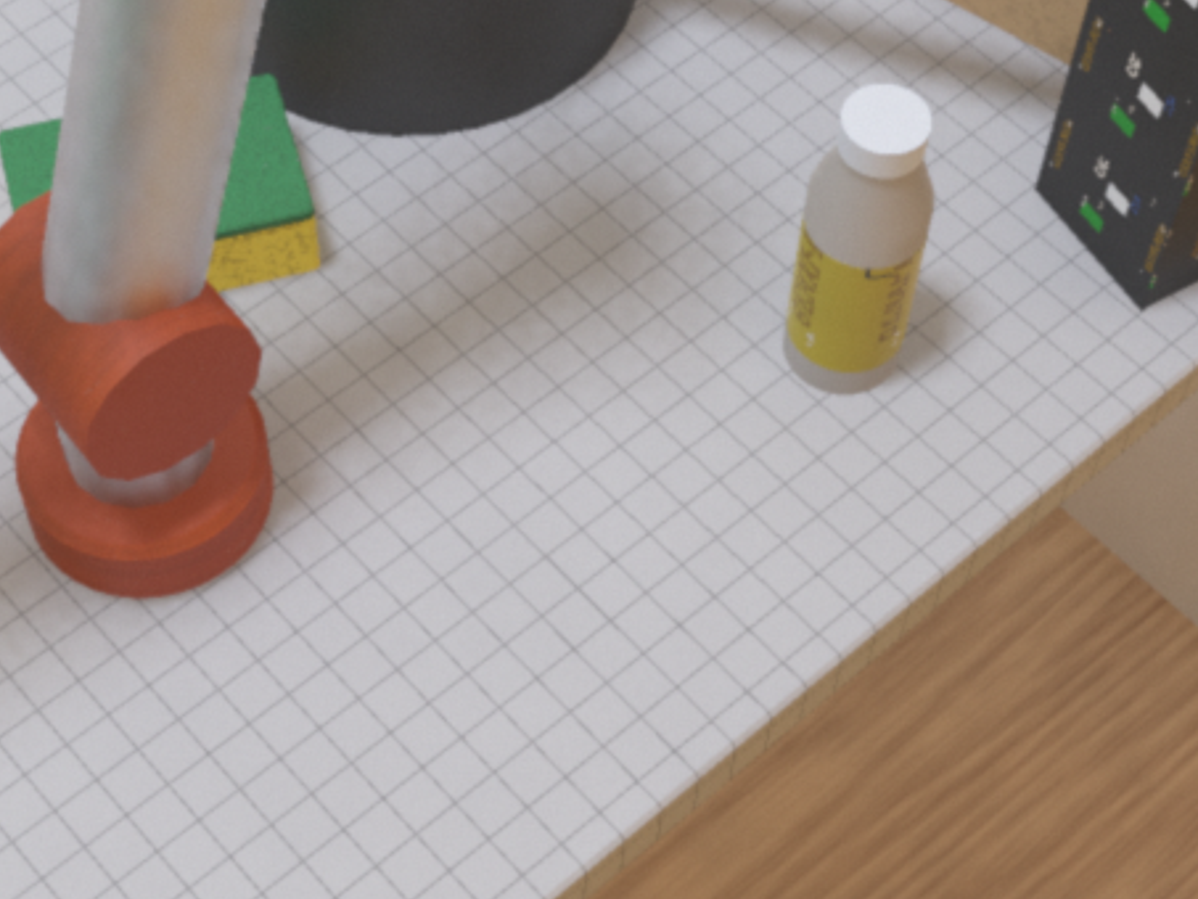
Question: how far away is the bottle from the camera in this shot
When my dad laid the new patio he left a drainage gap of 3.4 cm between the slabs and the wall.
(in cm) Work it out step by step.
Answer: Actual size: about 4.2 cm
Edge pixels: (802, 227), (921, 251)
Apparent size = sqrt((921 - 802)^2 + (251 - 227)^2) = 121 px
Focal length: about 2490 px
Depth = focal length * actual size / apparent size = 2490 * 4.2 / 121 = 86.4 cm
